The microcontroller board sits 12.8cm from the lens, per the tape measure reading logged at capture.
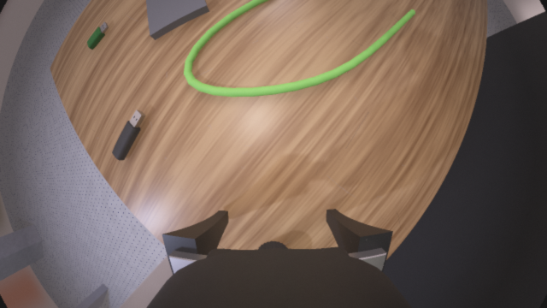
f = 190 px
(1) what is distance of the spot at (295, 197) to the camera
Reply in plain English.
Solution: 13.5cm from the camera.
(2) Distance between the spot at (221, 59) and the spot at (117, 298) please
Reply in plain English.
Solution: It comes to 175cm.
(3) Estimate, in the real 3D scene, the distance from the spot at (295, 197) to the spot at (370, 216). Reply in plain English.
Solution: Around 6.6cm.
